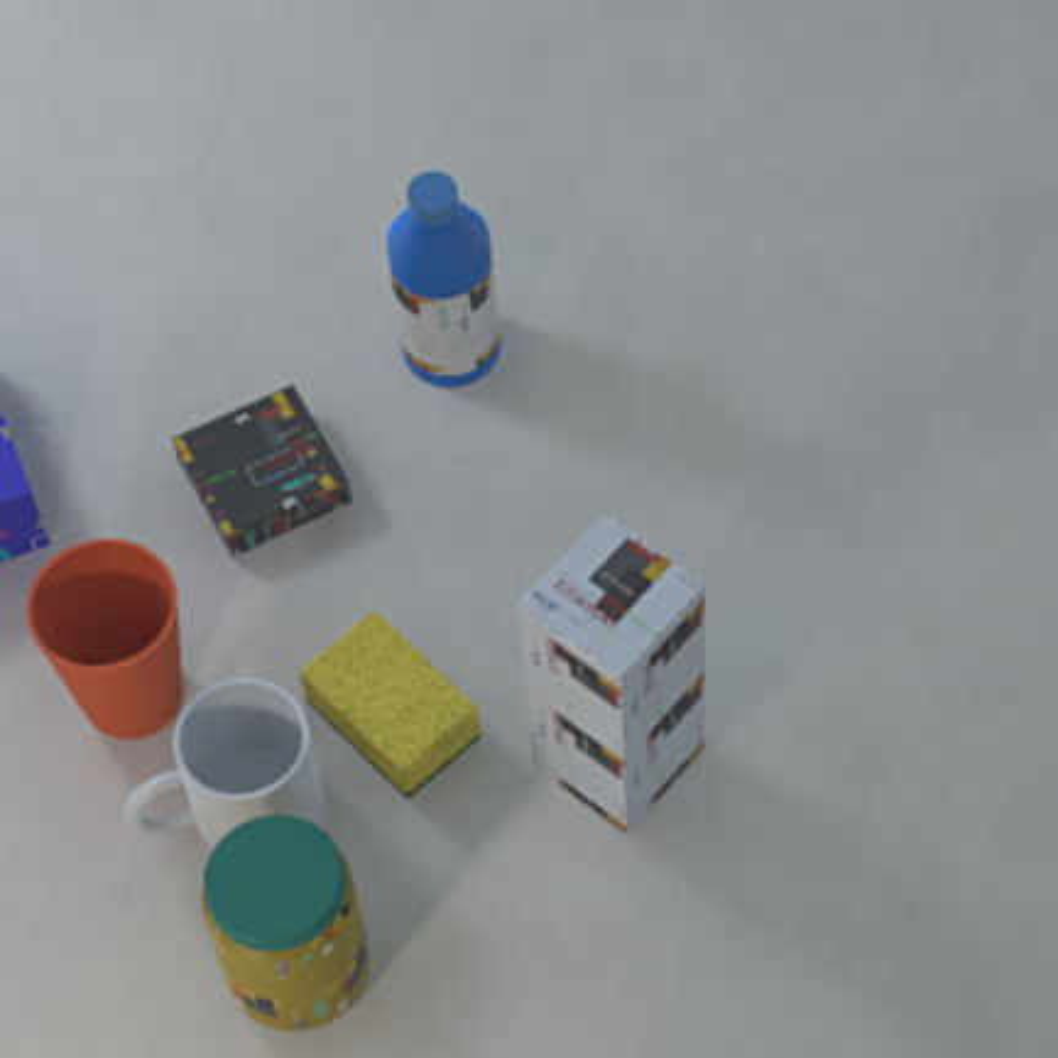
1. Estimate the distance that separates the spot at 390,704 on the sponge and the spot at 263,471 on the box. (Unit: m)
0.19 m.
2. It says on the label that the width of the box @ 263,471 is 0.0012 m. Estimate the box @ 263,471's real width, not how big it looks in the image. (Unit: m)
I think there's been a mix-up: it looks like 0.08 m, not 0.0012 m.
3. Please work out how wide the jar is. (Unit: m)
0.08 m.
